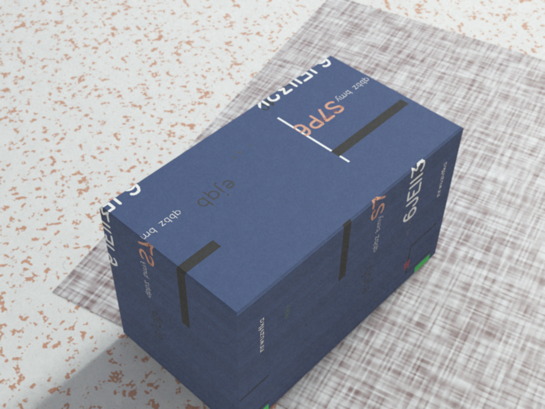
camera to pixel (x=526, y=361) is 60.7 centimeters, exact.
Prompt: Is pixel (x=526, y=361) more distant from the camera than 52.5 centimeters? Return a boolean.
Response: True

